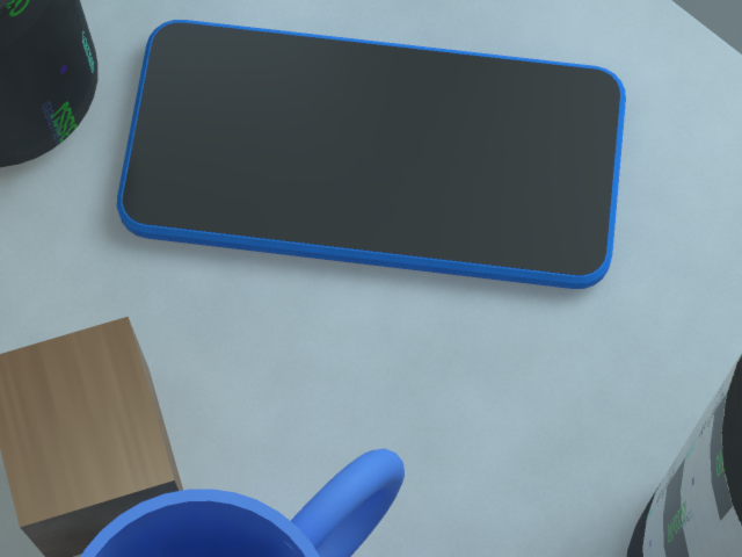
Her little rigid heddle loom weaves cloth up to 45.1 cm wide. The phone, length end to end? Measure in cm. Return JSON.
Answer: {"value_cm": 15.1}
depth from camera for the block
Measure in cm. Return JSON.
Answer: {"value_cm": 47.8}
